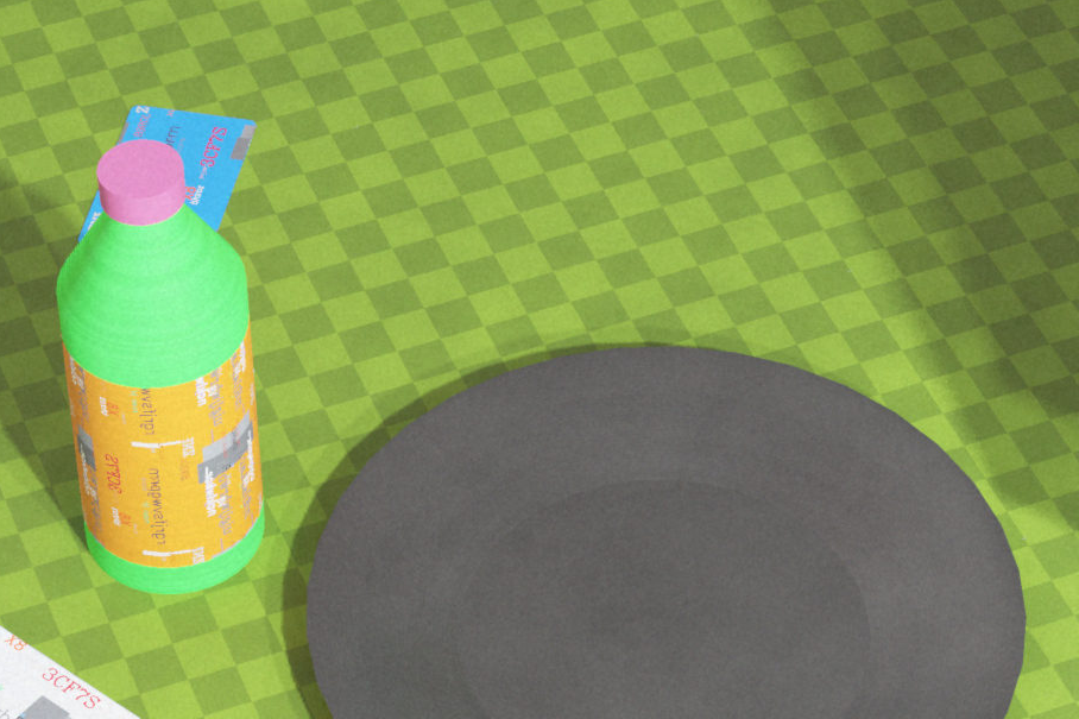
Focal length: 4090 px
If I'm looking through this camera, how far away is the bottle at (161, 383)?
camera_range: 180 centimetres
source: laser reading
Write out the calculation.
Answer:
Distance from the camera: about 180.0 cm (from the question)
So the depth is 180.0 cm.
